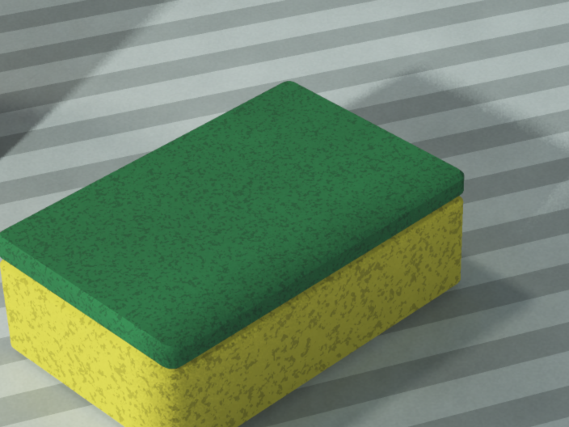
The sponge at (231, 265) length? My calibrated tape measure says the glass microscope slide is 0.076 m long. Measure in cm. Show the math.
Distance ~ 44.6 cm
Endpoints: (50, 374), (407, 141)
Apparent size = sqrt((407 - 50)**2 + (374 - 141)**2) = 426 px
Focal length ~ 2010 px
True size = distance * apparent size / focal length = 44.6 * 426 / 2010 = 9.5 cm
